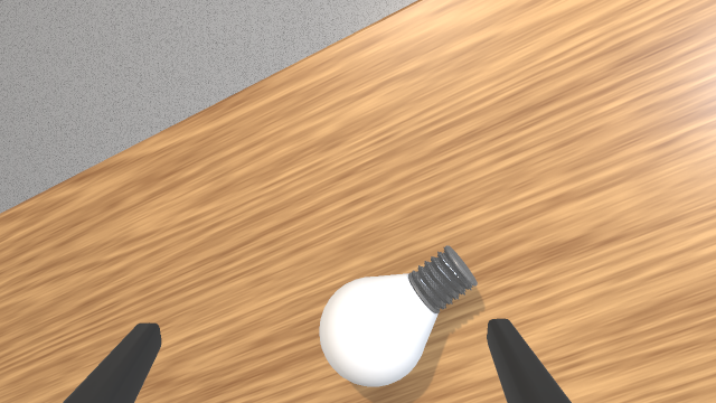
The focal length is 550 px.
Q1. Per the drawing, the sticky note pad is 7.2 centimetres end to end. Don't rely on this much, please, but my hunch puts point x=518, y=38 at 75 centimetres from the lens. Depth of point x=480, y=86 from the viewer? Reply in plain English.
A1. 30.4 centimetres or so.

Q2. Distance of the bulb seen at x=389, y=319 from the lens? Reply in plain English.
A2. 26.7 centimetres.

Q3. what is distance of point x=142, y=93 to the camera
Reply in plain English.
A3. 126 centimetres from the camera.

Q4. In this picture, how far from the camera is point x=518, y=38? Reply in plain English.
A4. It's 29.9 centimetres away.

